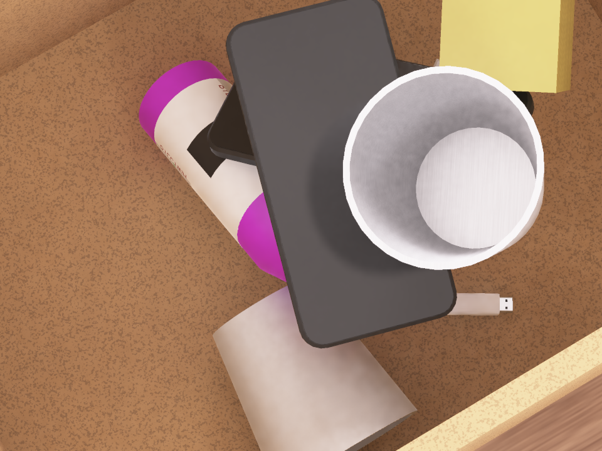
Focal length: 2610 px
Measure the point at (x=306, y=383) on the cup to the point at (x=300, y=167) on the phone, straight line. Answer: 0.11 meters.
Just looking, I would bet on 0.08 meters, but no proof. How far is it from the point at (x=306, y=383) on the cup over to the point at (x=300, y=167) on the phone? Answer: 0.11 meters.
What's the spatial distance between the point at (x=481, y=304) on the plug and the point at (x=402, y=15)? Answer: 0.16 meters.
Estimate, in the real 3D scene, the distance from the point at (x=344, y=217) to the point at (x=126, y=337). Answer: 0.16 meters.
